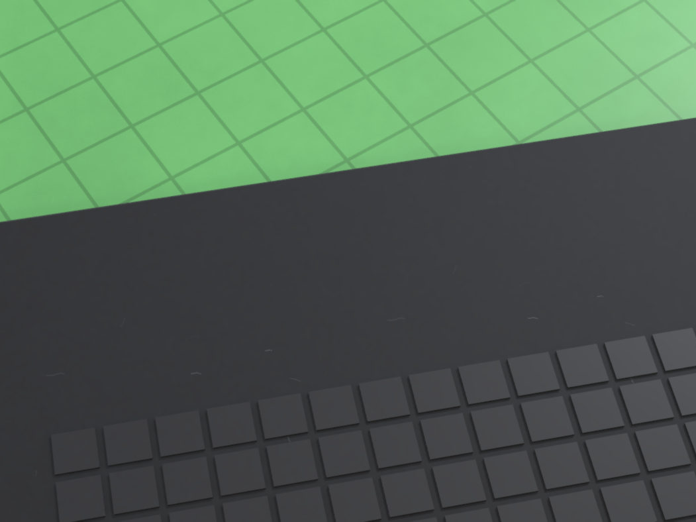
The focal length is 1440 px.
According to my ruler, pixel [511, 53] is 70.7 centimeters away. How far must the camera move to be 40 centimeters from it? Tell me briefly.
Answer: It works out to 30.7 centimeters.
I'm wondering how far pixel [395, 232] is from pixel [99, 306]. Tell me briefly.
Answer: From pixel [99, 306] to pixel [395, 232] it is 13.2 centimeters.
